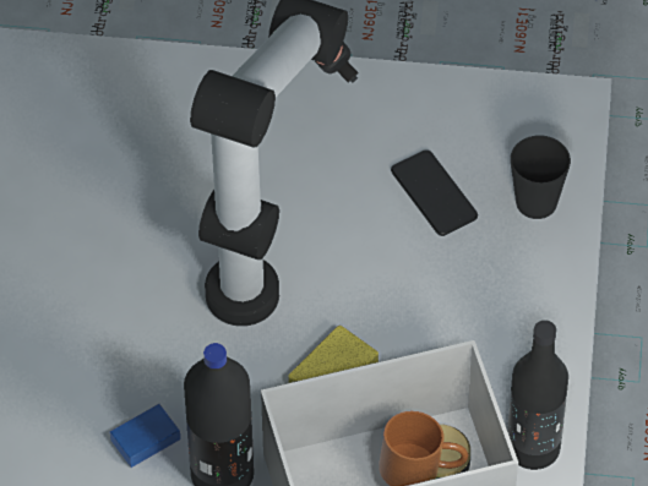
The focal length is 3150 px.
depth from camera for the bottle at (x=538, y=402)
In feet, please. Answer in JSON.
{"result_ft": 13.8}

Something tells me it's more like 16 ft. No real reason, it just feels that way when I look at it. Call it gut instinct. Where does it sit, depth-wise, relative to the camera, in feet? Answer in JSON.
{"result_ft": 13.8}

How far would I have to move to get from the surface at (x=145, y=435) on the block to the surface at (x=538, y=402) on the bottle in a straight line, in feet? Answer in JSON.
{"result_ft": 1.8}

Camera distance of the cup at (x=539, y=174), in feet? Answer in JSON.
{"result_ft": 15.1}

